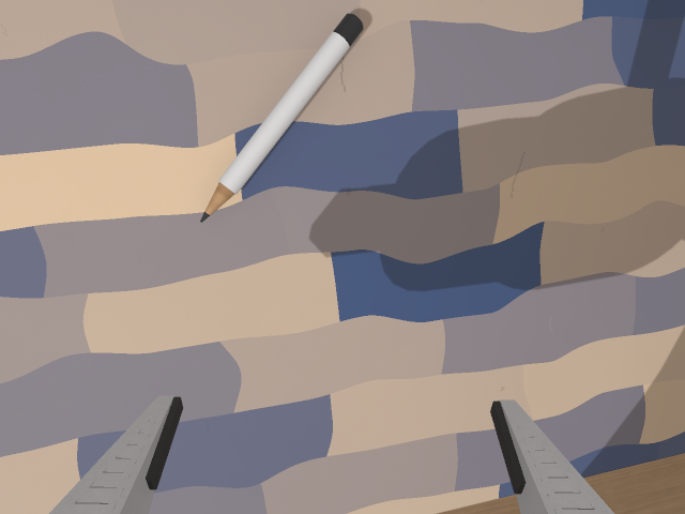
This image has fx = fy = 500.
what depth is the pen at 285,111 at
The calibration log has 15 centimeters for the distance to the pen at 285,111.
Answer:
15 centimeters
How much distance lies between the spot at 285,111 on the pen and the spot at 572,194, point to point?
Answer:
Roughly 11 centimeters
